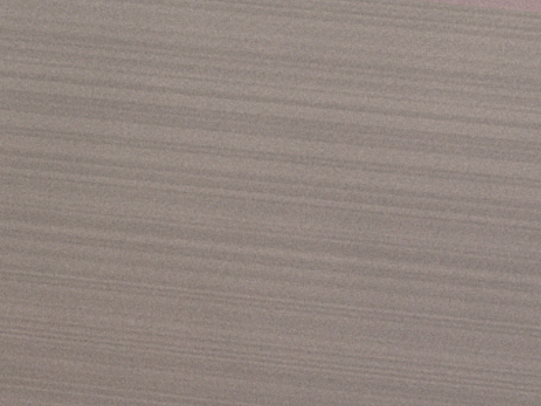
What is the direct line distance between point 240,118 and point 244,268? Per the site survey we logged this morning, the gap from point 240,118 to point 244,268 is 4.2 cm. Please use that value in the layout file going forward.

4.2 cm

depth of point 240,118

51.5 cm

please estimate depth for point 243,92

51.3 cm

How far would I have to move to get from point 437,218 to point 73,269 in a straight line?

10.2 cm

